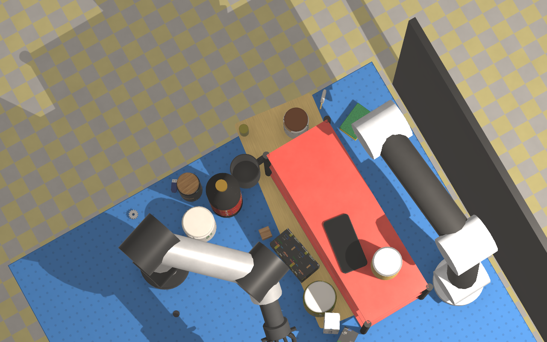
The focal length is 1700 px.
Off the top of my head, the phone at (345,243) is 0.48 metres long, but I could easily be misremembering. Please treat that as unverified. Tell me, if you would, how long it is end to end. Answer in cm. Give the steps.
Depth ≈ 428.7 cm
Edges: (334, 217), (355, 269)
Apparent span = √((355 - 334)² + (269 - 217)²) = 56 px
True span = depth × apparent span / focal length = 428.7 × 56 / 1700 = 14.1 cm
